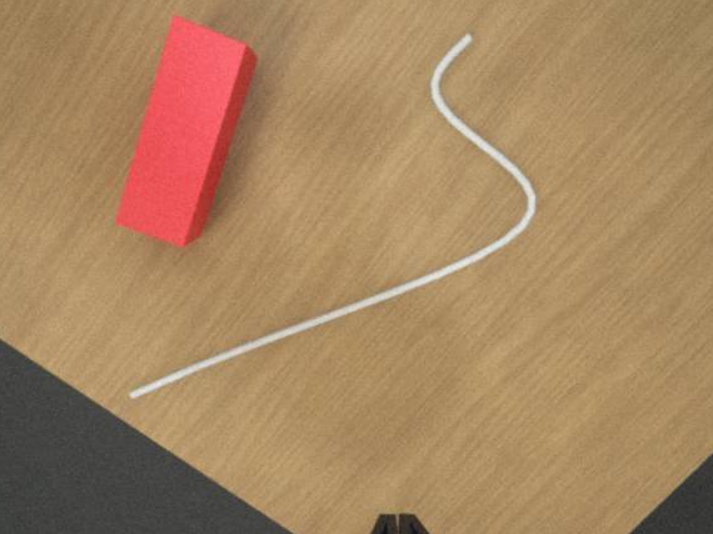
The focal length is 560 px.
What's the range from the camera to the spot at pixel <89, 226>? 0.324m
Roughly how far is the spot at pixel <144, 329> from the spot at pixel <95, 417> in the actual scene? 1.157m
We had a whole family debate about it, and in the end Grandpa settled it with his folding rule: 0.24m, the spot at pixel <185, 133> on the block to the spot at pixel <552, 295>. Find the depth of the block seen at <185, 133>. 0.29m
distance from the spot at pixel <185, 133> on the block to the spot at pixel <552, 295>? 0.24m
